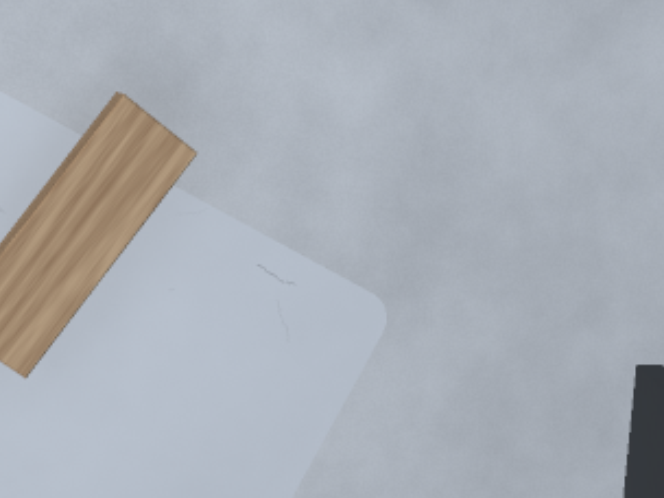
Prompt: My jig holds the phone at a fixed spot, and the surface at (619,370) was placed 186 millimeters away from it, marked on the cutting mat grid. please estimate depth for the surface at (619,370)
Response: 186 millimeters

